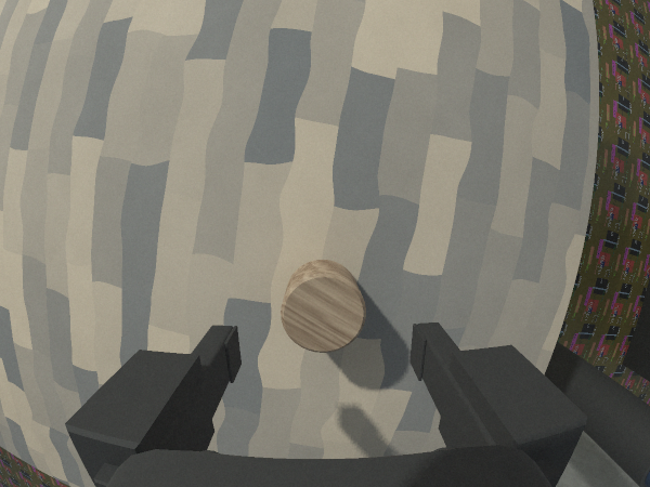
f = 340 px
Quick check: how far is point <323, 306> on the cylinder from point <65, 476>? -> 309 mm
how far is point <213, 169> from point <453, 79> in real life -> 134 mm
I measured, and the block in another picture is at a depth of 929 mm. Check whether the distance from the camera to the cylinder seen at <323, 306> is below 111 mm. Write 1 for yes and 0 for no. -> 0
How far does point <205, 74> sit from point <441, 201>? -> 140 mm
